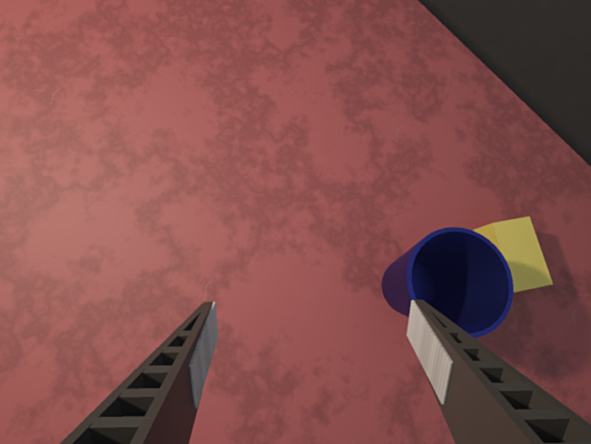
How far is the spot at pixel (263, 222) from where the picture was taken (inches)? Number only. 11.6
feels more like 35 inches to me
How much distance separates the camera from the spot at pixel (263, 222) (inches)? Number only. 11.6
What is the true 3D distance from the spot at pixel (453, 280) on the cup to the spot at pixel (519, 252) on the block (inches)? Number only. 2.4
